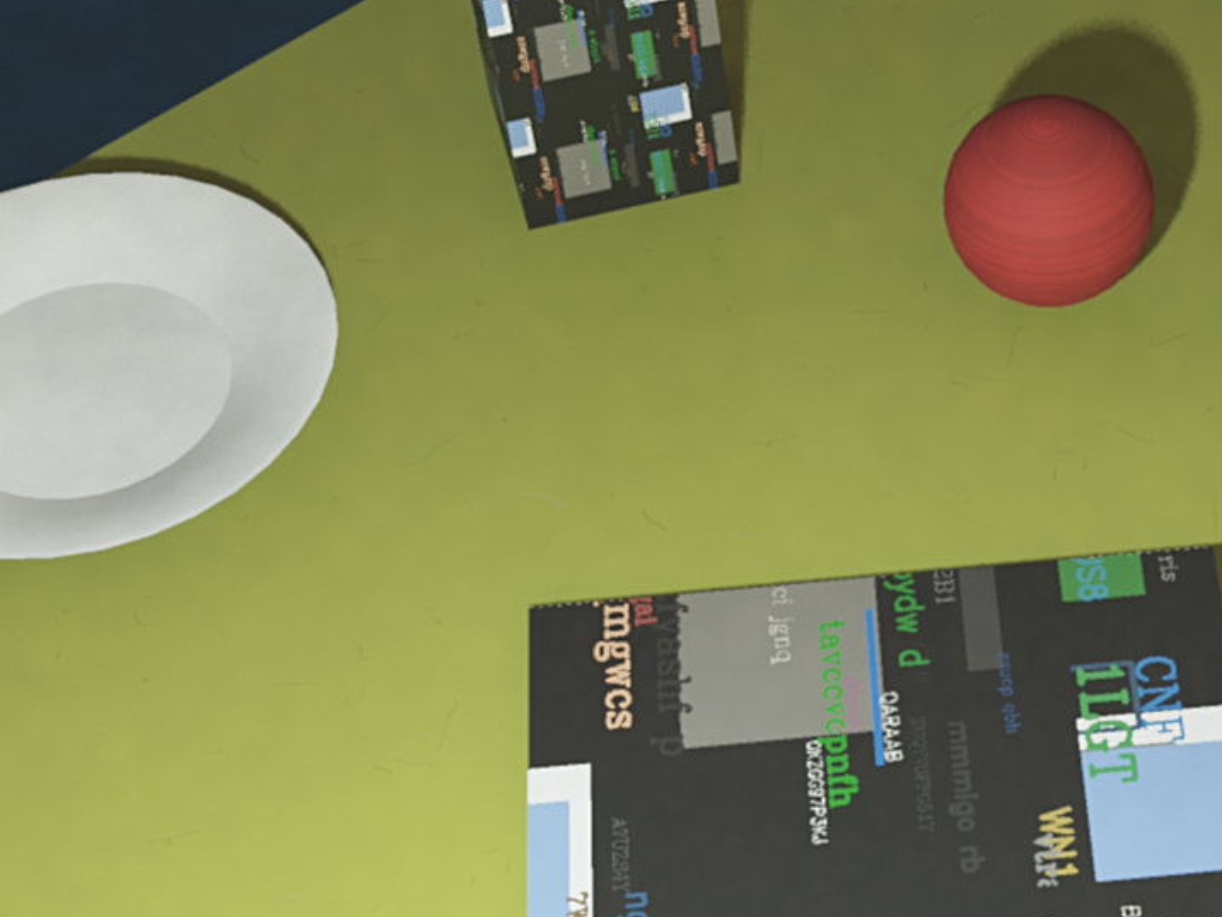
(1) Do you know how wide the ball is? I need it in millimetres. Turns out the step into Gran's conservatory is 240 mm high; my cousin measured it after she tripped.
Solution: 65 mm.
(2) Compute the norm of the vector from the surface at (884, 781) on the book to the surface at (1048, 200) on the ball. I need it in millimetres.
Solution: 196 mm.
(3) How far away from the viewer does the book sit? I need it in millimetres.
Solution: 1029 mm.
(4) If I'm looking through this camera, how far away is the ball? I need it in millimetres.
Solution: 1107 mm.
